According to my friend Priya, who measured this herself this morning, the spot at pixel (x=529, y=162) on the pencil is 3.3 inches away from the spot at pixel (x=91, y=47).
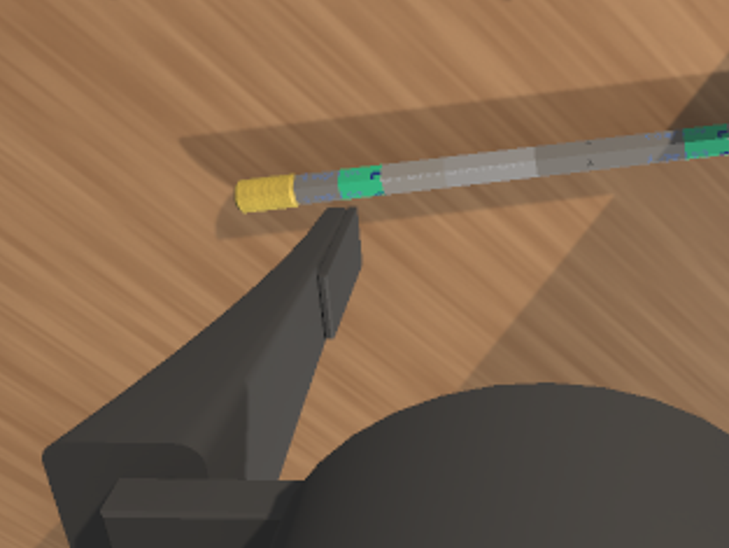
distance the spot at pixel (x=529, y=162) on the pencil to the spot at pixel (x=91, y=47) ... 3.3 inches
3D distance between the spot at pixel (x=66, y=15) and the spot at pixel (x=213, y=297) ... 2.5 inches
